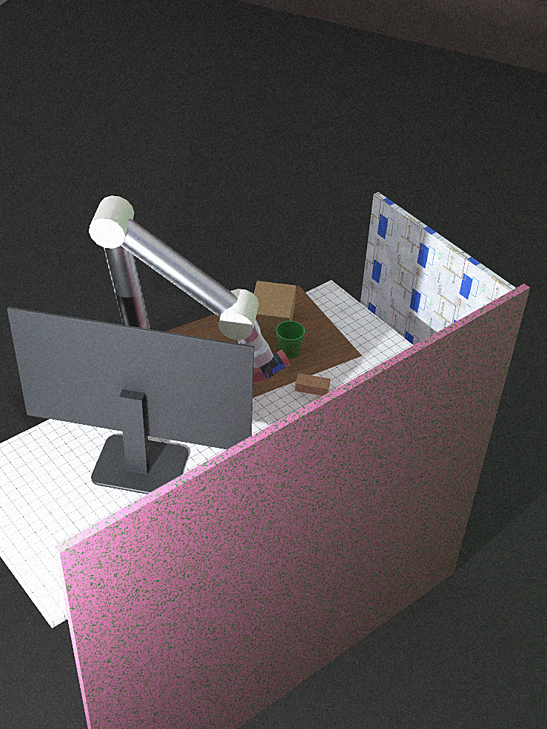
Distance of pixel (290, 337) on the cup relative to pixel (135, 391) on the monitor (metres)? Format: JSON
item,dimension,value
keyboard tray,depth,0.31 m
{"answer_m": 0.66}
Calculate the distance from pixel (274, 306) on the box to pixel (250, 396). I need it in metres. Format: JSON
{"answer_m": 0.65}
